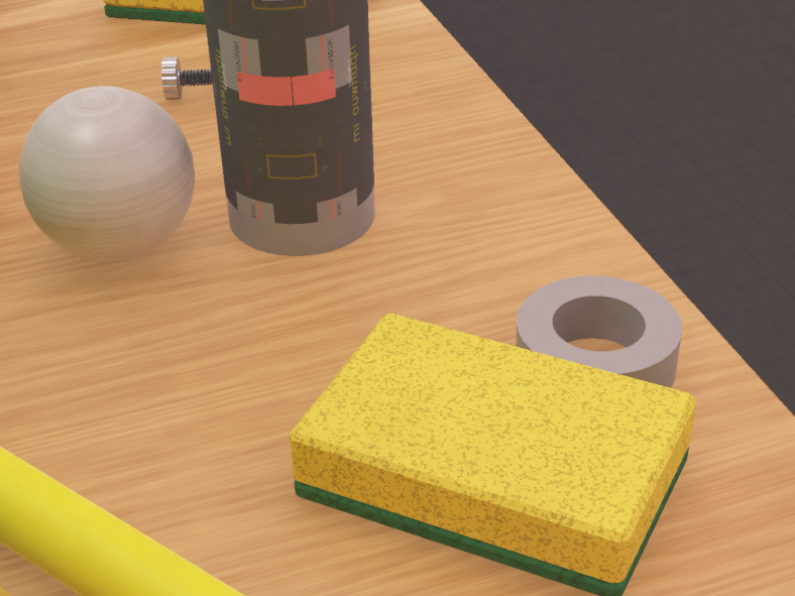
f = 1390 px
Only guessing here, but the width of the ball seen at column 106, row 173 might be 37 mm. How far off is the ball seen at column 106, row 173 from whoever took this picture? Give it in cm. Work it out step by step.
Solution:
Physical size ≈ 6.4 cm
Edges: (19, 173), (194, 173)
Size in the image = 194 − 19 = 175 px
Depth = focal length × physical size ÷ size in the image = 1390 × 6.4 ÷ 175 = 50.8 cm
